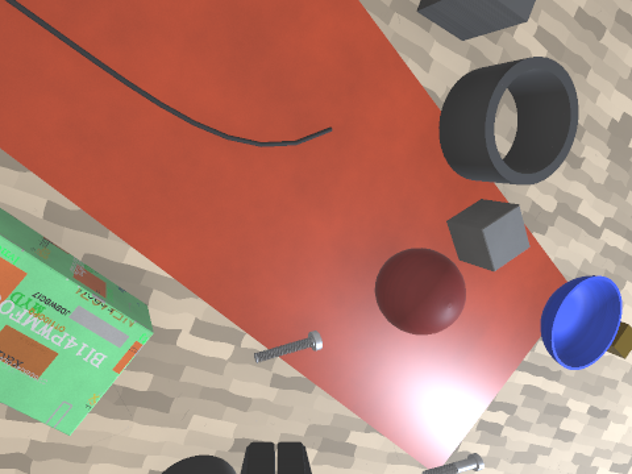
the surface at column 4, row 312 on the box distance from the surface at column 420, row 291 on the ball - 10 inches
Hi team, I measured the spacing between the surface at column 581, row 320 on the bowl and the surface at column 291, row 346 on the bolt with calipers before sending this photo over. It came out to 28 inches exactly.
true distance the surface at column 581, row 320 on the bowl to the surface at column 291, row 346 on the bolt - 28 inches
